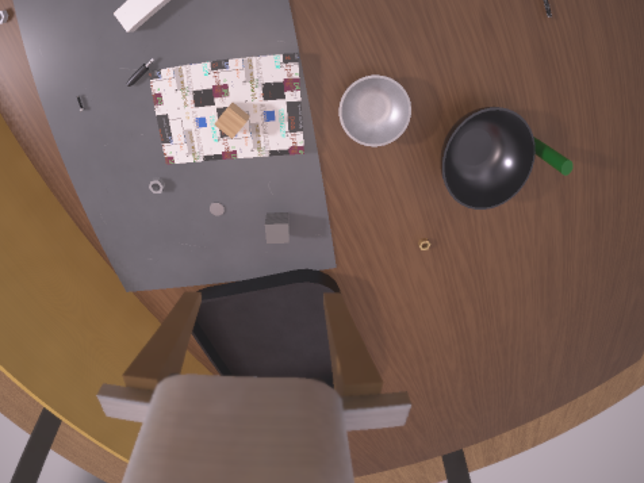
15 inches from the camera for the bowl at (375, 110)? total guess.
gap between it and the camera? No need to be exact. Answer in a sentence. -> Relative to the camera, the bowl at (375, 110) sits at a depth of 16 inches.
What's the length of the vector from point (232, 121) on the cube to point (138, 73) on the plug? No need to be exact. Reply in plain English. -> Straight-line distance, point (232, 121) on the cube to point (138, 73) on the plug: 5 inches.
